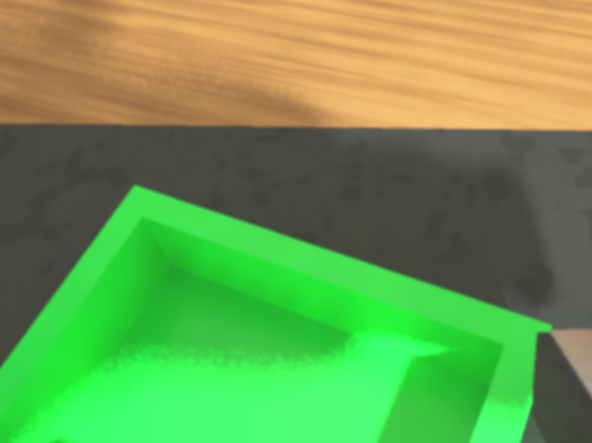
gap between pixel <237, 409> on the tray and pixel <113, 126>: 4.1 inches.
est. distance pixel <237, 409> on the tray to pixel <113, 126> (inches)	4.1
